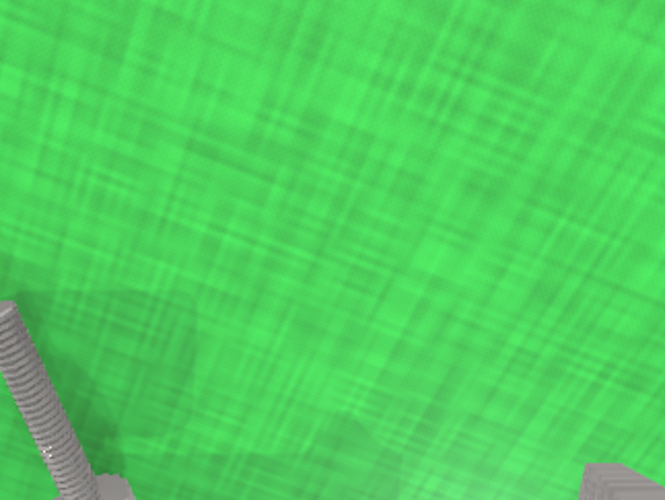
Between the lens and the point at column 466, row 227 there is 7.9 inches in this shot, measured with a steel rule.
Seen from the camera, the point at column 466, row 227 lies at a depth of 7.9 inches.
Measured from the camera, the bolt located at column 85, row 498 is 8 inches away.
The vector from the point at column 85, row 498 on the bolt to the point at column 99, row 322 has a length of 2.2 inches.
